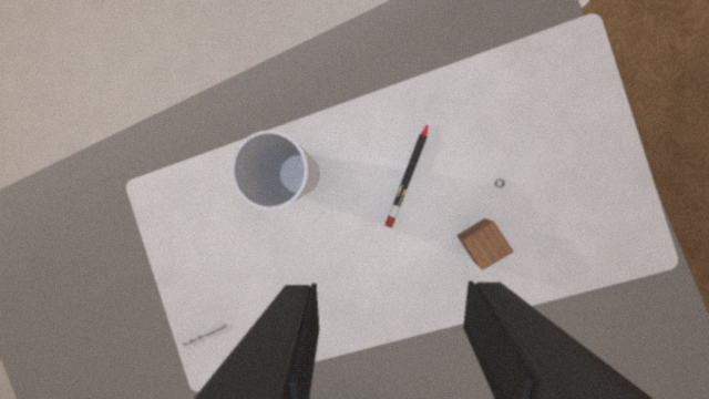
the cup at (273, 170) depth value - 36.7 cm
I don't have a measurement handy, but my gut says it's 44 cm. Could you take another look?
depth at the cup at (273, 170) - 36.7 cm
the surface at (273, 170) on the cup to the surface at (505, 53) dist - 28.6 cm
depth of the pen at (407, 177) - 36.3 cm
